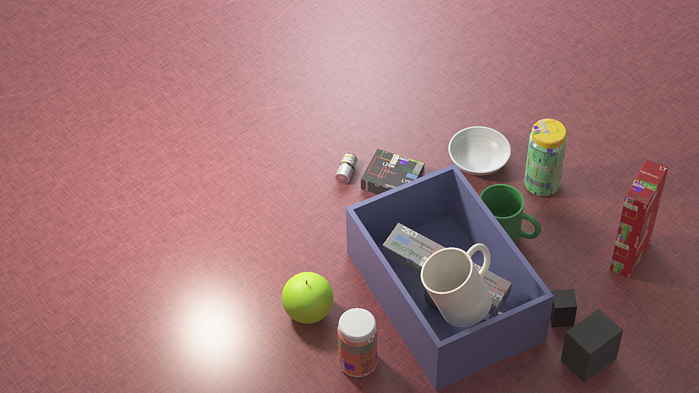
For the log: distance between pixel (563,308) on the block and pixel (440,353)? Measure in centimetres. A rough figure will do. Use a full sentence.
The 3D distance between pixel (563,308) on the block and pixel (440,353) comes to 23 cm.

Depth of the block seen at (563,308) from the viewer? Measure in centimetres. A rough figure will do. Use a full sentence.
In camera coordinates, the block seen at (563,308) has a depth of 217 cm.

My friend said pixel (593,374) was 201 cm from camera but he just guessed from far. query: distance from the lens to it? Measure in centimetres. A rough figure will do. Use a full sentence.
The camera is separated from pixel (593,374) by 214 cm.

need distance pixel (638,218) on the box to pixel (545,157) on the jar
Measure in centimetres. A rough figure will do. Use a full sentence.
Measured in 3D, the distance from pixel (638,218) on the box to pixel (545,157) on the jar is 21 cm.

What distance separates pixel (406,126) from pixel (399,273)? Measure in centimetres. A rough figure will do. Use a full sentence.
The 3D distance between pixel (406,126) and pixel (399,273) comes to 33 cm.

